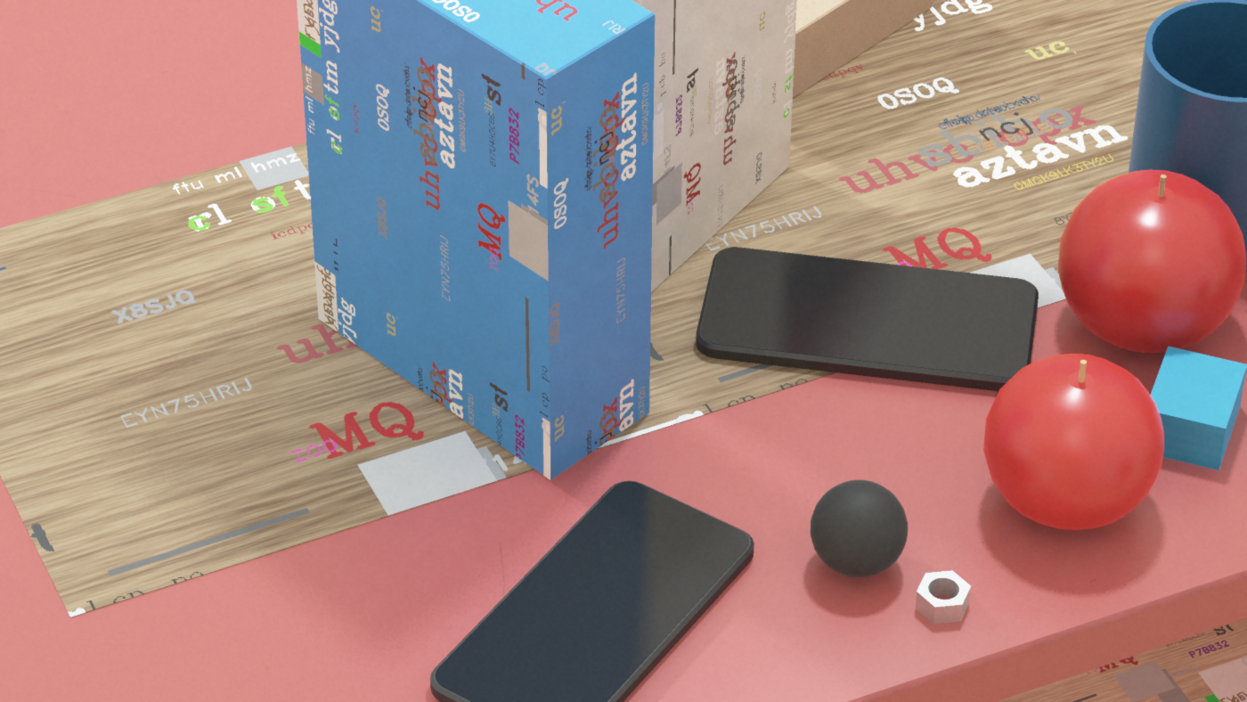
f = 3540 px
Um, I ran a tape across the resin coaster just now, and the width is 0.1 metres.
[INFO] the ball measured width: 0.04 metres.
